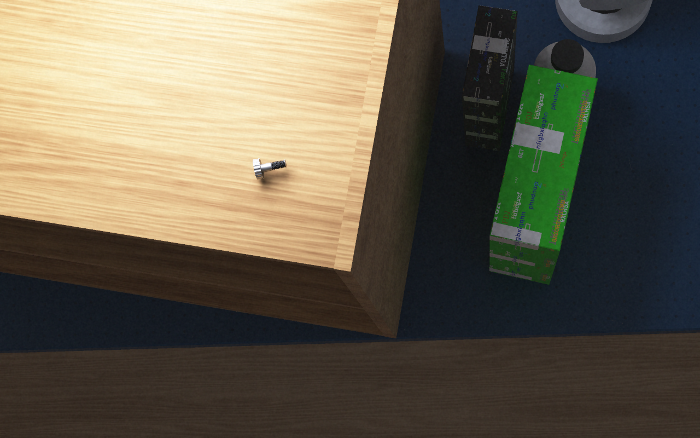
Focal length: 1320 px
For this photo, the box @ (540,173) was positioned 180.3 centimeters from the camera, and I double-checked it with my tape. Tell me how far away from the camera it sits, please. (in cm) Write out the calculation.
Distance from the camera ~ 180.3 cm (as stated)
So the depth is 180.3 cm.
